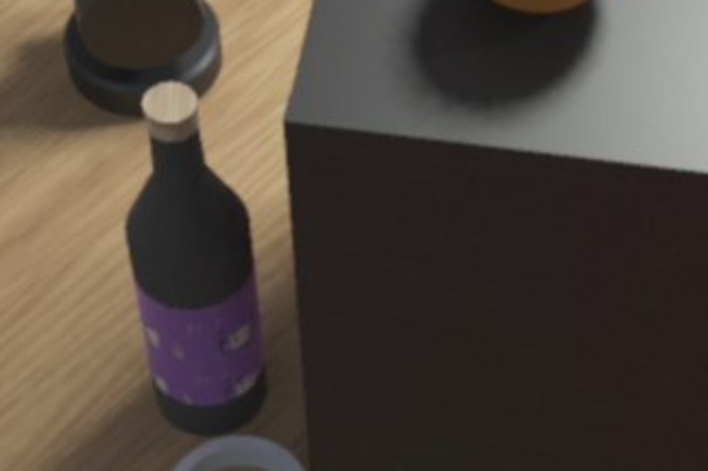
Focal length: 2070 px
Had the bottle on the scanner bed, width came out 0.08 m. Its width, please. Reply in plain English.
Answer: In reality, the bottle is 0.08 m wide.
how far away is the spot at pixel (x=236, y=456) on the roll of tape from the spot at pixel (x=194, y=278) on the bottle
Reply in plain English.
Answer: The segment joining the spot at pixel (x=194, y=278) on the bottle and the spot at pixel (x=236, y=456) on the roll of tape has a length of 0.19 m.
